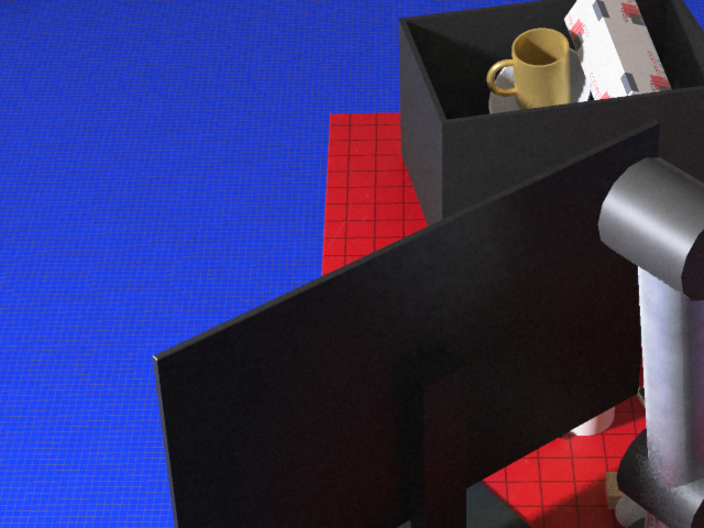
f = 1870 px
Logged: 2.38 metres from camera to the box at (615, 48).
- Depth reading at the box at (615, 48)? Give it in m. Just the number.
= 2.38
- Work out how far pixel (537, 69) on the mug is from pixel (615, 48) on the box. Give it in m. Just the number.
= 0.1
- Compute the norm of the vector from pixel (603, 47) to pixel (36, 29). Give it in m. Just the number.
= 2.59
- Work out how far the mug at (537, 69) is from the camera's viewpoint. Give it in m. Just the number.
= 2.41
